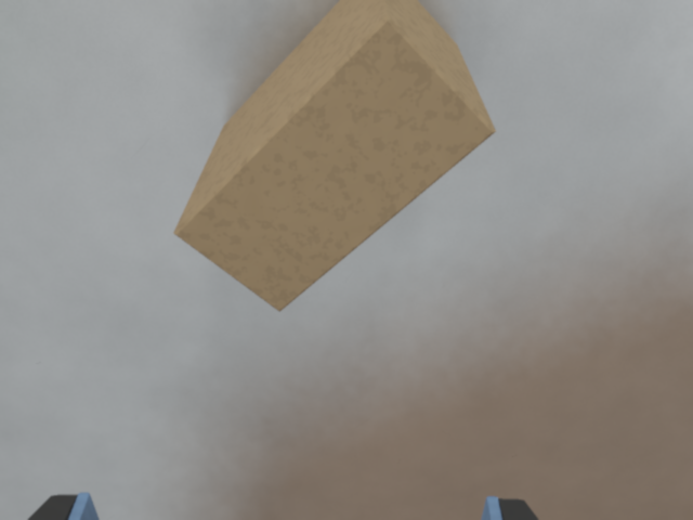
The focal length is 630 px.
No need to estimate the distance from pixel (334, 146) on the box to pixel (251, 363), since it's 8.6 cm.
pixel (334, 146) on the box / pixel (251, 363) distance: 8.6 cm
